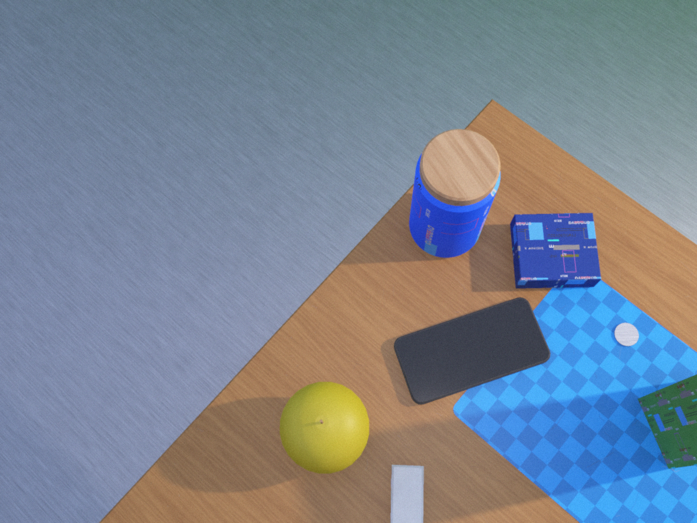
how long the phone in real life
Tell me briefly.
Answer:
Maybe 144 mm.
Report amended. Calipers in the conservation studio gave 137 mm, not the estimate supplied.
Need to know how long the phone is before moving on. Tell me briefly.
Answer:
137 mm, going by the figure you gave.
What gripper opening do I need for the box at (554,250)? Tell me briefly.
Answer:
79 mm
